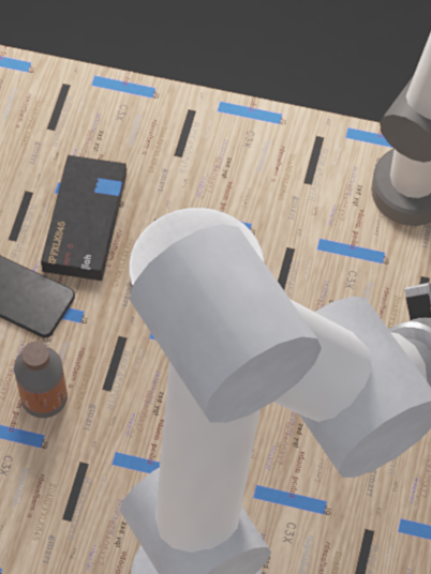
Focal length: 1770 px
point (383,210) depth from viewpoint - 7 feet.
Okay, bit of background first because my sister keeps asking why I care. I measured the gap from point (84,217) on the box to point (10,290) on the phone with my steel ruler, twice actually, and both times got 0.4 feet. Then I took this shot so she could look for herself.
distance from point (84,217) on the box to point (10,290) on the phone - 0.4 feet.
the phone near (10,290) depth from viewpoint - 6.7 feet.
